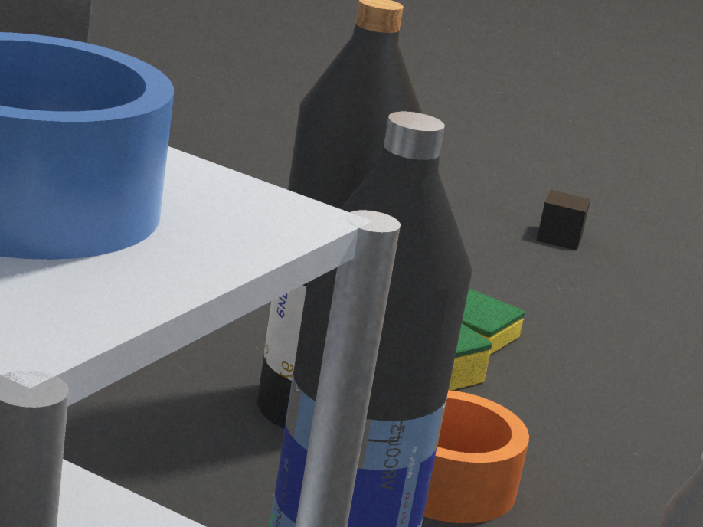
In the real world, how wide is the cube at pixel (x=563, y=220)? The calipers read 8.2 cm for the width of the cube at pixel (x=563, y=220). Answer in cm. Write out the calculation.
True size = 8.2 cm (as stated)
No estimate is needed, so the answer is 8.2 cm.
